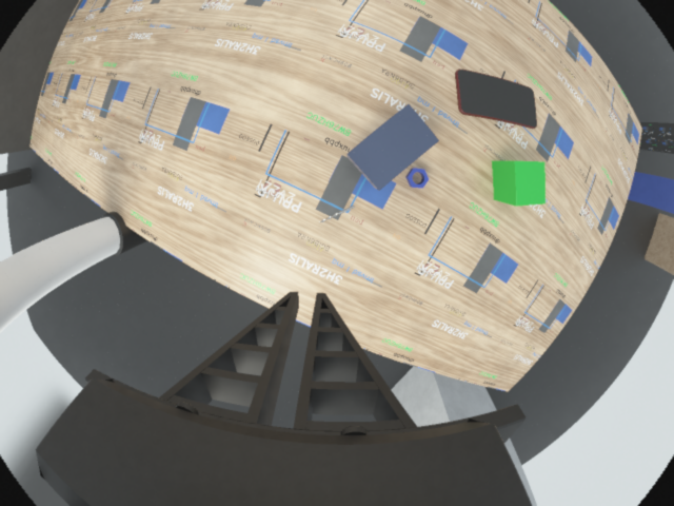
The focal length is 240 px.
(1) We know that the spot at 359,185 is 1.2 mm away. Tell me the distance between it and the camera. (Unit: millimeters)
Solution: 1.2 mm can't be right. It looks like about 316 mm.
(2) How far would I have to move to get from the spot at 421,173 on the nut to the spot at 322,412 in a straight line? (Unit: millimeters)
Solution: 302 mm.
